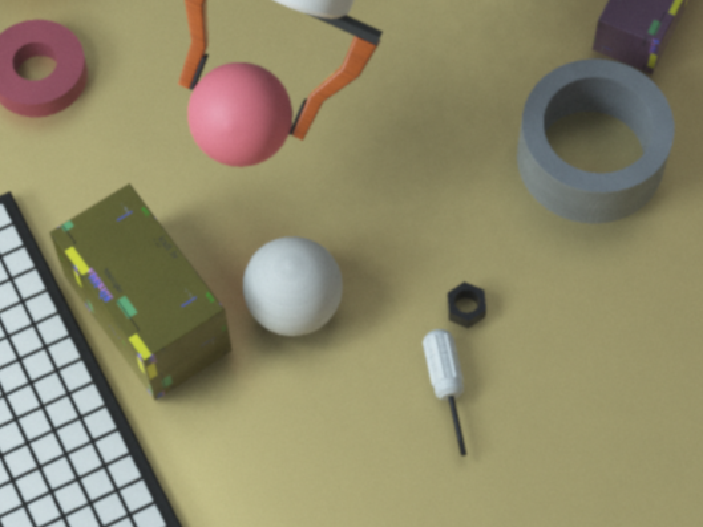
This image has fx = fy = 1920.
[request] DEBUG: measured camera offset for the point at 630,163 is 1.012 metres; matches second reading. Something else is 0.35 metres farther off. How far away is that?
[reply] 1.362 metres
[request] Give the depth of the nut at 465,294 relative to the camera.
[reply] Approx. 0.975 metres
